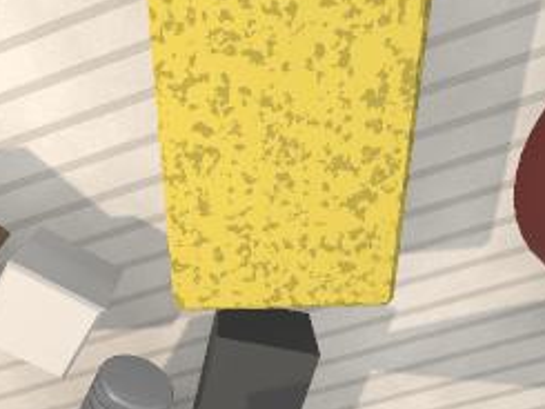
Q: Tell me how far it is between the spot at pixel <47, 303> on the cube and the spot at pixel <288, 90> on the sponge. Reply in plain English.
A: Somewhere around 89 mm.
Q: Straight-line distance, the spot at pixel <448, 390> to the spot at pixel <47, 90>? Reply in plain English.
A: Roughly 179 mm in a straight line.
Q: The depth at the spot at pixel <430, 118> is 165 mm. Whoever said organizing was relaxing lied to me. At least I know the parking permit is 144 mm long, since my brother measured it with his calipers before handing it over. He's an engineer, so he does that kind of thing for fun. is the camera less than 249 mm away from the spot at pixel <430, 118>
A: yes
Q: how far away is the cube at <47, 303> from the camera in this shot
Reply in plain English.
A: That's 141 mm.
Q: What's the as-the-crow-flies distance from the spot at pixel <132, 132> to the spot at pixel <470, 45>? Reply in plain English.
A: Straight line: 102 mm.
